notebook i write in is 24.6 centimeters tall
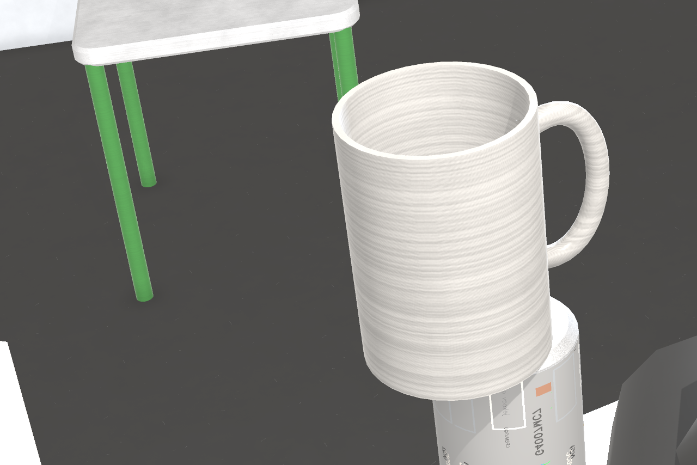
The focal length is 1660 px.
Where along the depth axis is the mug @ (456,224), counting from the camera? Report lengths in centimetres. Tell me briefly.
62.9 centimeters.
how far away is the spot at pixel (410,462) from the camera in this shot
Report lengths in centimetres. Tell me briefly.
Somewhere near 229.5 centimeters.
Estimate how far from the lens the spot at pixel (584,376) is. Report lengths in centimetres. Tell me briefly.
Its depth is about 241.3 centimeters.
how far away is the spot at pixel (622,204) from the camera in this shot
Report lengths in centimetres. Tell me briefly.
Close to 280.1 centimeters.
